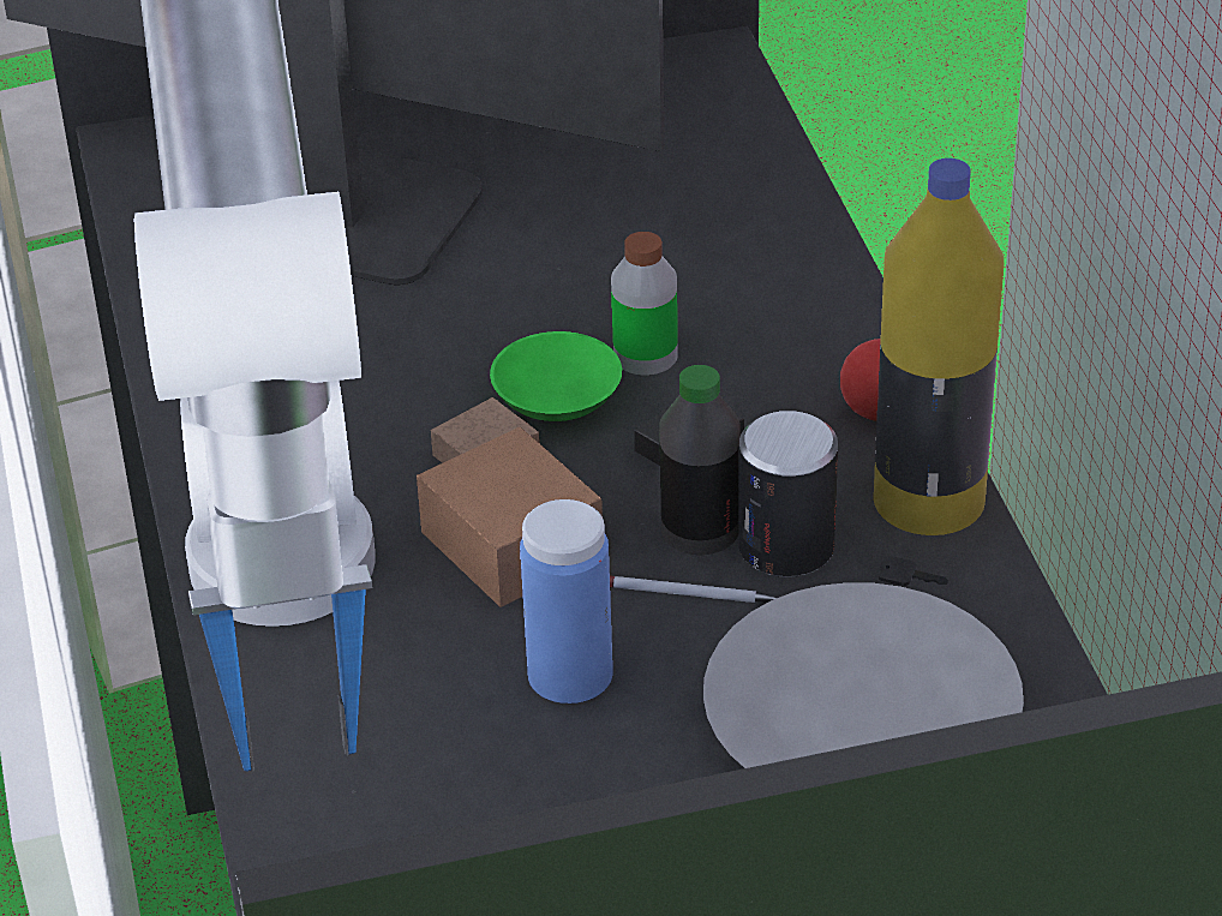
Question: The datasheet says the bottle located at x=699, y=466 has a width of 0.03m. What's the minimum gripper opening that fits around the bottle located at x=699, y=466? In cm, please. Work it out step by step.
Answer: True span = 3.0 cm, as given
Answer: 3.0 cm
